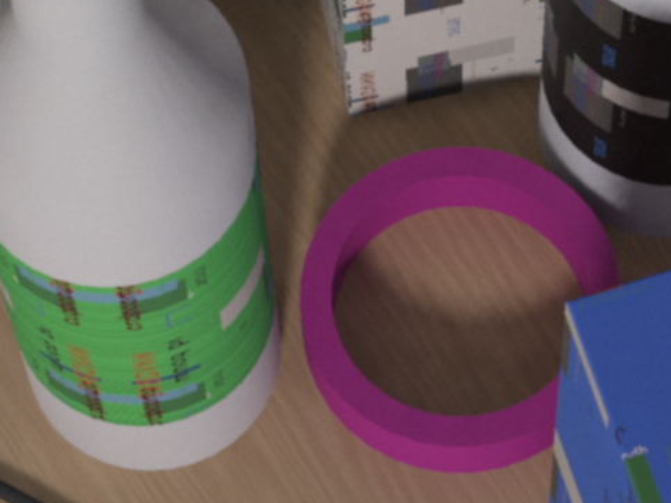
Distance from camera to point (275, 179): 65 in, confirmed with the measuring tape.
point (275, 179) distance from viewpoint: 65 in
